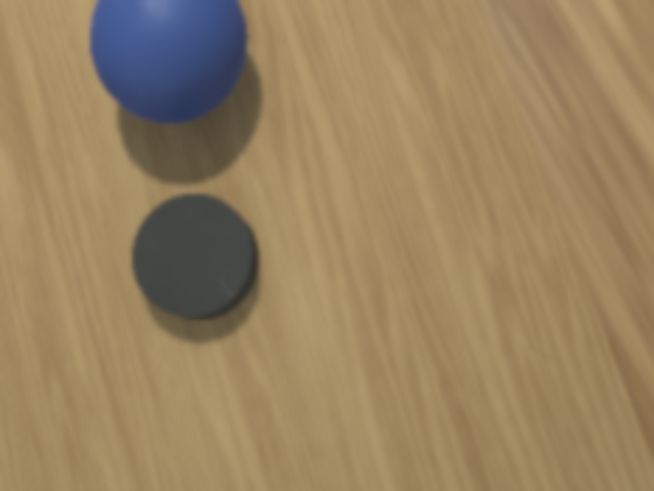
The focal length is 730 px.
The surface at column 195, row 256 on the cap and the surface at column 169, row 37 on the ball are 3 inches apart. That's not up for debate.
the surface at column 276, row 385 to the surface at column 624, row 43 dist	7 inches
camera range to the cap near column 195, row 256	10 inches
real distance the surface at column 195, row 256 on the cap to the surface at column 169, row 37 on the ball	3 inches
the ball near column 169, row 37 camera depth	9 inches
